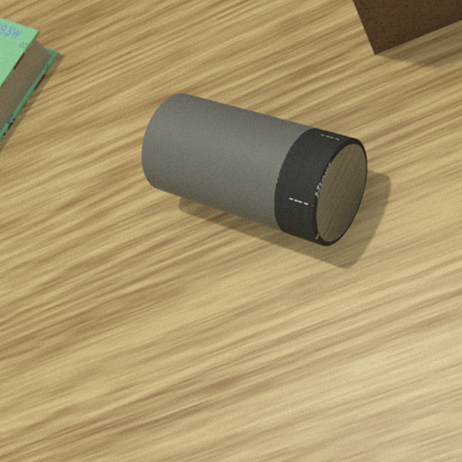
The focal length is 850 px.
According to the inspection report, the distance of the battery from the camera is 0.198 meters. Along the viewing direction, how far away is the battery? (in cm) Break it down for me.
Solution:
Distance ≈ 19.8 cm (from the question)
There's nothing to calculate: the depth is 19.8 cm.
